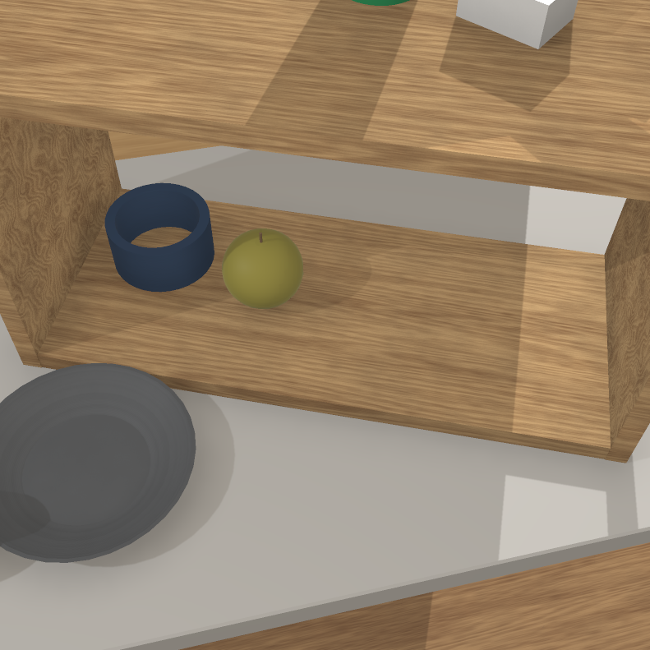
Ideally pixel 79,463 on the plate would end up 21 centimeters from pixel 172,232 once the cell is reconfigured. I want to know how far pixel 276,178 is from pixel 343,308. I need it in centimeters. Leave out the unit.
20.7

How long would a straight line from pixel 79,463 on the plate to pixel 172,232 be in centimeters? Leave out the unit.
25.2

